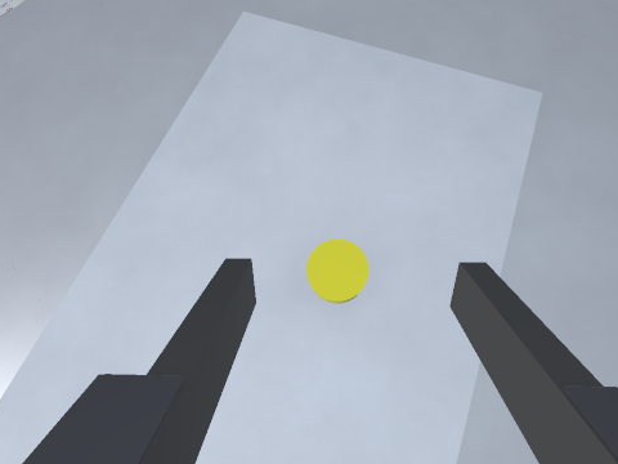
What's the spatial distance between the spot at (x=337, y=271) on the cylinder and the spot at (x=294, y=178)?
Approximately 73 mm.
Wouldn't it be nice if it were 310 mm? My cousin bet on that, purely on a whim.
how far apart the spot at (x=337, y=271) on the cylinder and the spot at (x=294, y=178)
Approximately 73 mm.
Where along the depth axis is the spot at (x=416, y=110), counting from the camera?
Approximately 199 mm.
